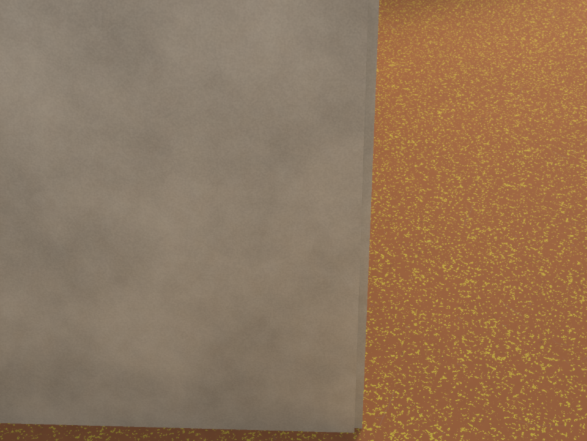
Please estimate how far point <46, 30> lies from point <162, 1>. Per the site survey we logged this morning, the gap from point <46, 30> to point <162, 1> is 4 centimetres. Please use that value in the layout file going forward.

4 centimetres

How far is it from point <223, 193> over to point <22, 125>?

around 7.3 centimetres

